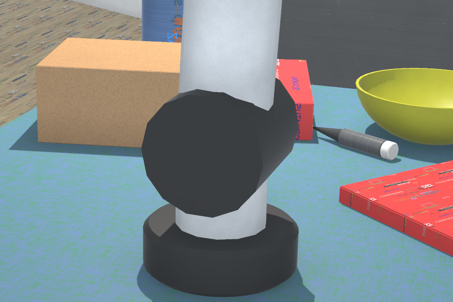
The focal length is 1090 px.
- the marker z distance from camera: 1.065 m
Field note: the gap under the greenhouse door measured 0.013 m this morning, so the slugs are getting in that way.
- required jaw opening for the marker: 0.017 m
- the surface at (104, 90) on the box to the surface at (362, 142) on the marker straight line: 0.256 m
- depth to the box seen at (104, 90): 1.054 m
